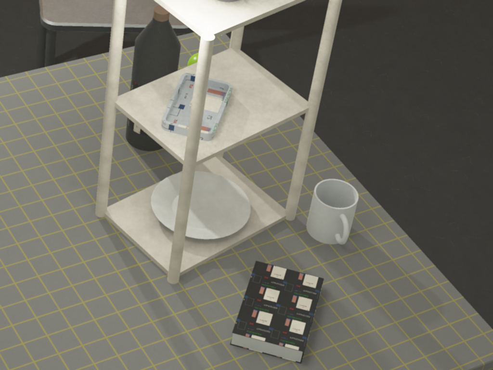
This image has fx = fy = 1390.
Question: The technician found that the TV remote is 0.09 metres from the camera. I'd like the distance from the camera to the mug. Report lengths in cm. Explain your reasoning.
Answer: Physical size ≈ 8.2 cm
Edge pixels: (310, 206), (353, 216)
Size in the image = √((353 − 310)² + (216 − 206)²) = 44 px
Depth = focal length × physical size ÷ size in the image = 1390 × 8.2 ÷ 44 = 259.0 cm
